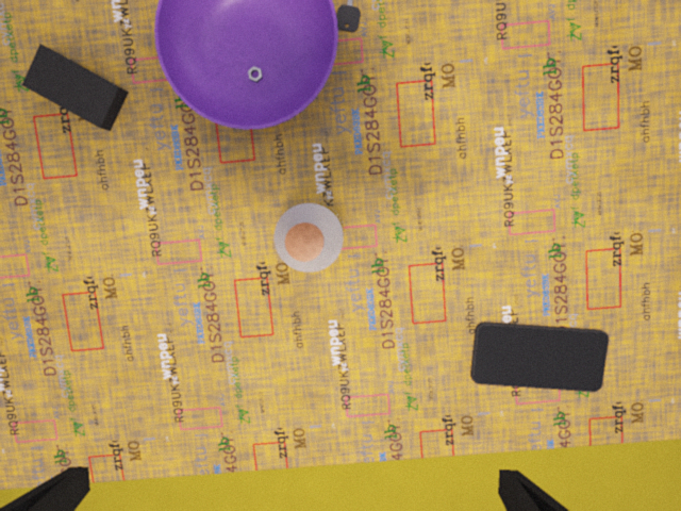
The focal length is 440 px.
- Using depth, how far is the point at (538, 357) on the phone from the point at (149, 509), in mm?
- Around 1167 millimeters
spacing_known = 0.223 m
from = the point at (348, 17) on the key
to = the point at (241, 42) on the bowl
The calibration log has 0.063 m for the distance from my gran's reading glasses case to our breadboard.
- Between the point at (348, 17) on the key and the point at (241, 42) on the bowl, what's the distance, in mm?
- 223 millimeters
